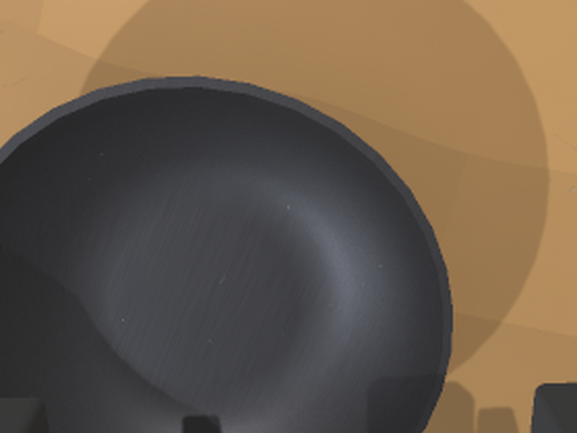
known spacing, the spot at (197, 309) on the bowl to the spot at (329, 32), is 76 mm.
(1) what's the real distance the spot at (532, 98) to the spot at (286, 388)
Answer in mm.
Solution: about 97 mm
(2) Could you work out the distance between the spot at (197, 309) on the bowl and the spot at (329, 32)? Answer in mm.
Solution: 76 mm
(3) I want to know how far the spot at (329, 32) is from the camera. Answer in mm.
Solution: about 198 mm
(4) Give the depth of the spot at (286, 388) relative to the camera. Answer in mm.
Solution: about 220 mm
